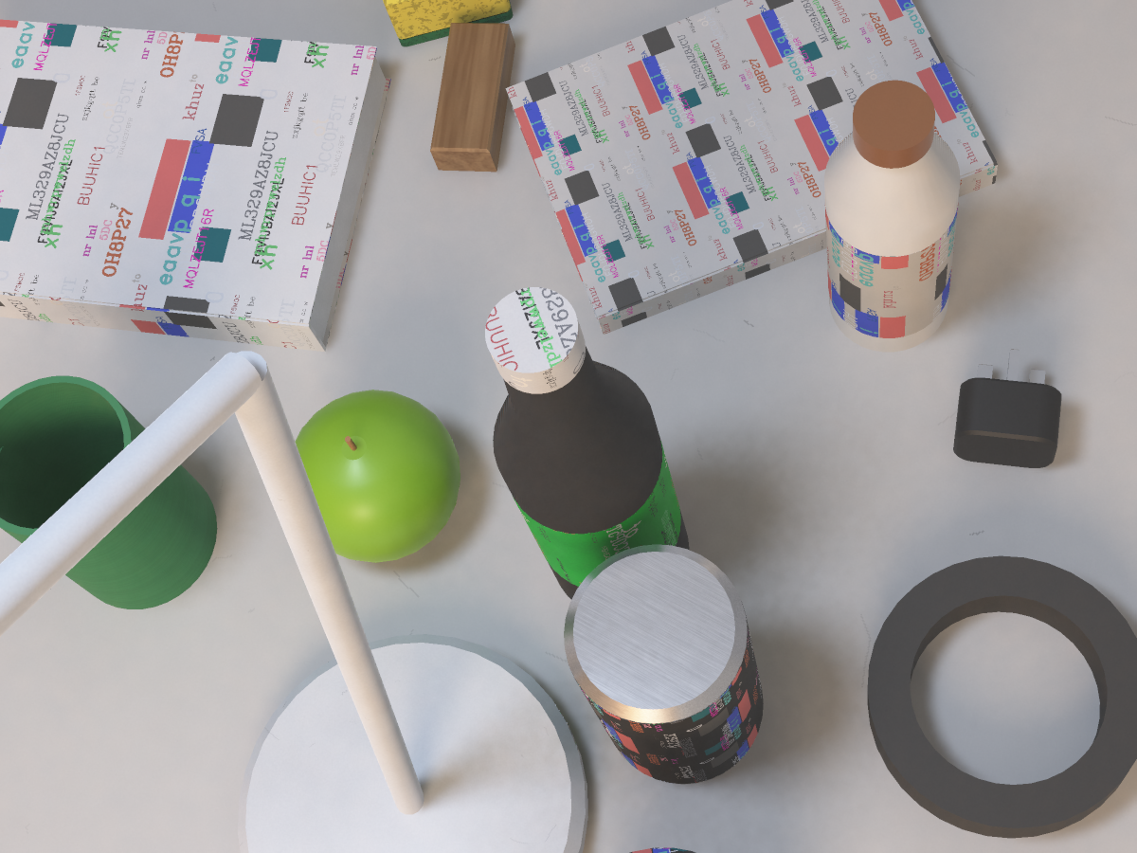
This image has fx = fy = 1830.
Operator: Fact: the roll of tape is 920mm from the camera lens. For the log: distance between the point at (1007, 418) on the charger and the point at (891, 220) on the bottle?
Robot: 135mm.
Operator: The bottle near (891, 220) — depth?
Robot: 881mm.
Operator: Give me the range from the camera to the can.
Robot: 811mm.
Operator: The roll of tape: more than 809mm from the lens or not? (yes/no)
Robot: Yes.
